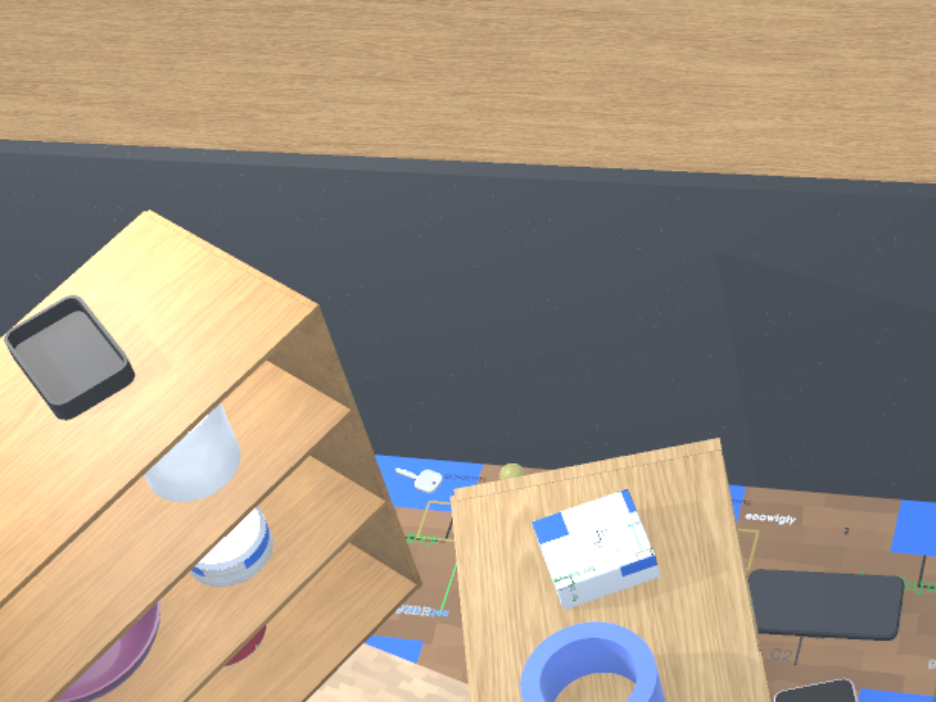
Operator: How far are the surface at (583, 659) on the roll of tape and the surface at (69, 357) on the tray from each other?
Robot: 0.54 metres
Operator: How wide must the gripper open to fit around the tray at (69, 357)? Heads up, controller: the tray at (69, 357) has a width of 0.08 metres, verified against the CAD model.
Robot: 0.08 metres
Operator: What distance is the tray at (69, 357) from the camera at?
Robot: 2.22 metres
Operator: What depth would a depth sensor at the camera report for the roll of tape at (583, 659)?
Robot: 2.02 metres
